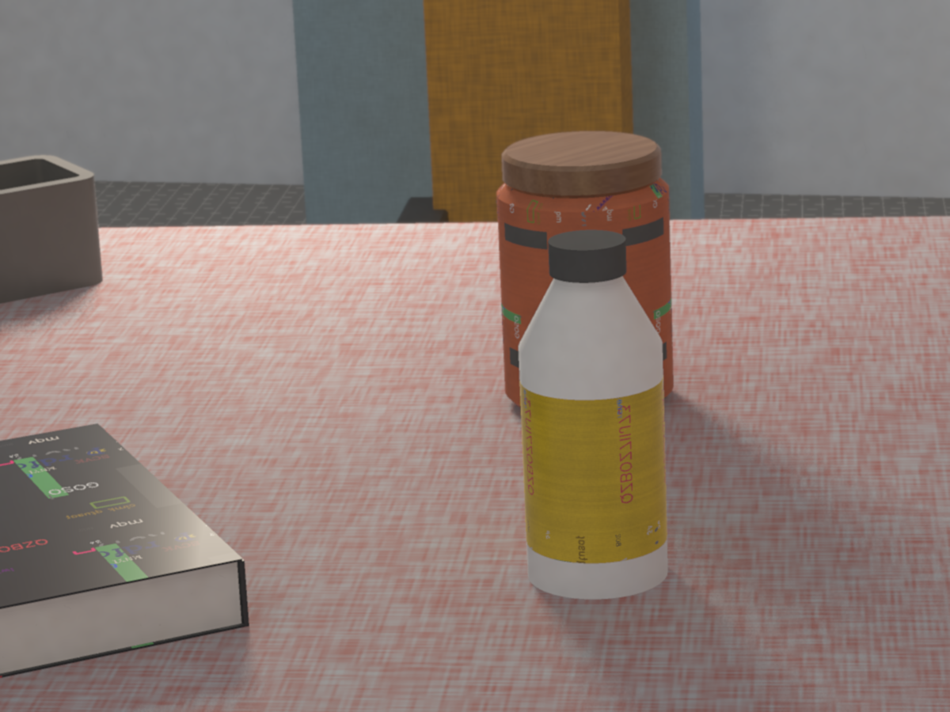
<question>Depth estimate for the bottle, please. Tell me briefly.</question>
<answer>109 cm from the camera.</answer>
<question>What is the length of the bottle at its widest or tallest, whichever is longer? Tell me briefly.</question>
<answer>Somewhere around 14.4 cm.</answer>
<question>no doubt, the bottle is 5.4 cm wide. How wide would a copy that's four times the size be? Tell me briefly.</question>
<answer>That would be 21.6 cm.</answer>
